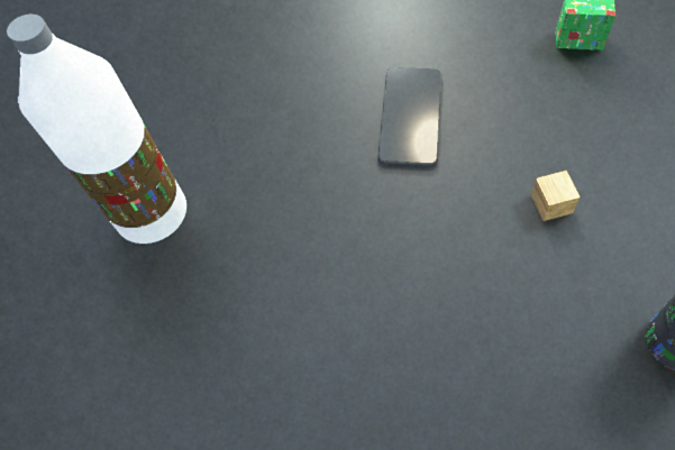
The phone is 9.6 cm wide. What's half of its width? 4.8 cm.
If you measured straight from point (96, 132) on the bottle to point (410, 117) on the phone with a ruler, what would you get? 50.9 cm.
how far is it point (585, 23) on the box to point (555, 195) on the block 34.5 cm.
